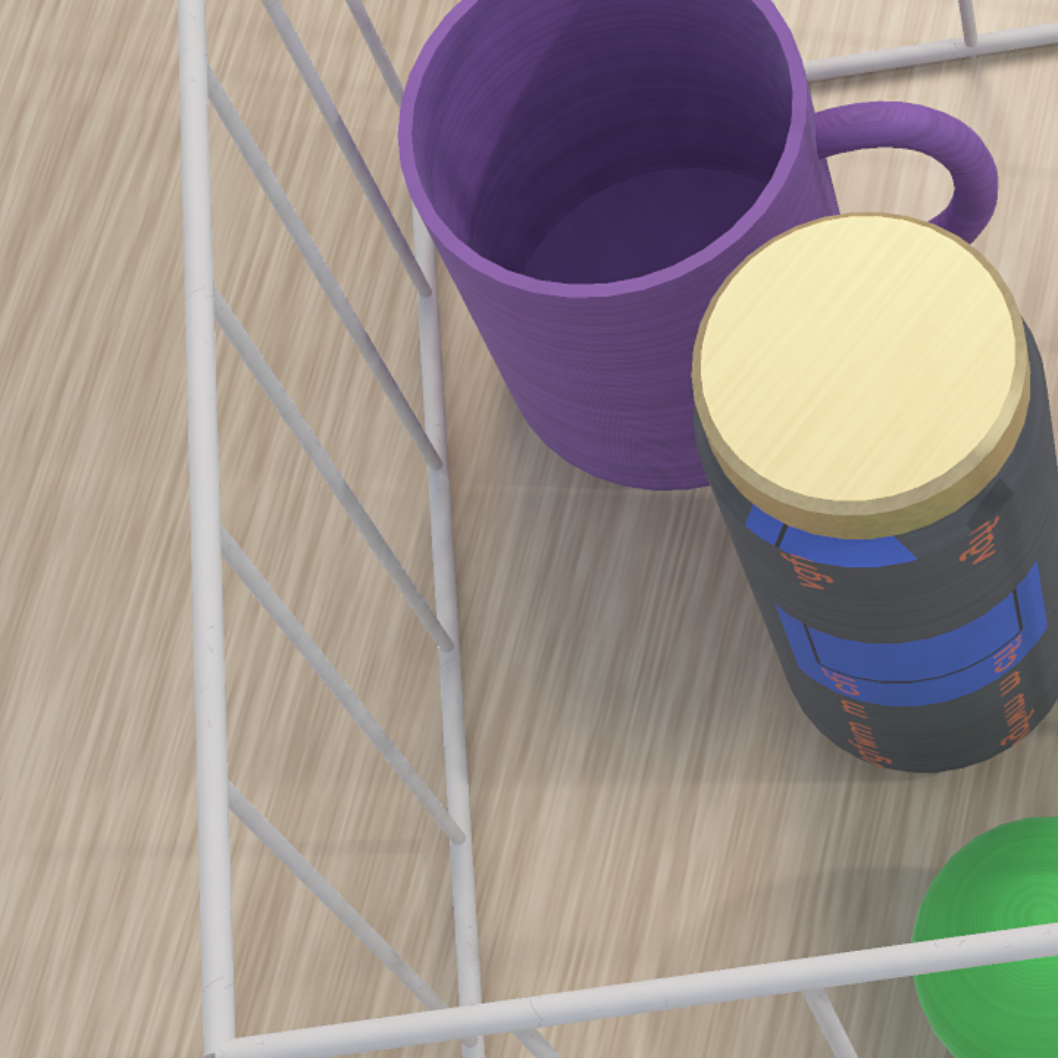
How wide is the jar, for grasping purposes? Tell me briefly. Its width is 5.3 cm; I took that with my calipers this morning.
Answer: 5.3 cm
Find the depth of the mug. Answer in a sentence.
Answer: The depth is 60.2 cm.
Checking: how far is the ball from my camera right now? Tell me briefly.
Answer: 48.9 cm from the camera.
